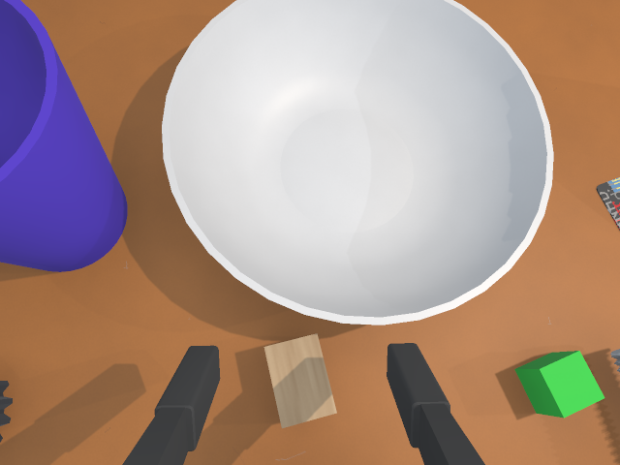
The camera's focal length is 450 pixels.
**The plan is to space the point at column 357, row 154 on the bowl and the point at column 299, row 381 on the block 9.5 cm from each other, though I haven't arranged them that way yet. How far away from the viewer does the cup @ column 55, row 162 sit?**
Close to 13.7 cm.

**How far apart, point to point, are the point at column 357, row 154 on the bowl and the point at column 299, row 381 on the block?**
roughly 12.1 cm

